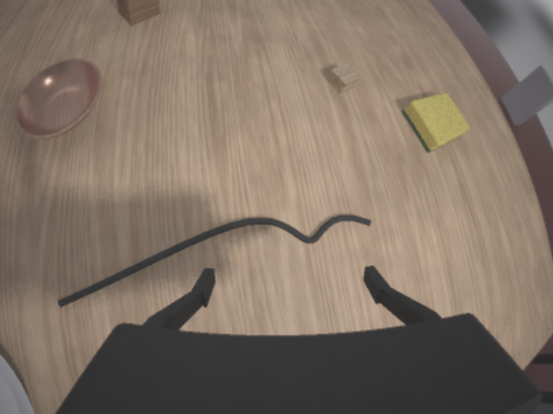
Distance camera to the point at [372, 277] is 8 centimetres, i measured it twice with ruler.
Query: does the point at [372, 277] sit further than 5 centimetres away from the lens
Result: Yes.
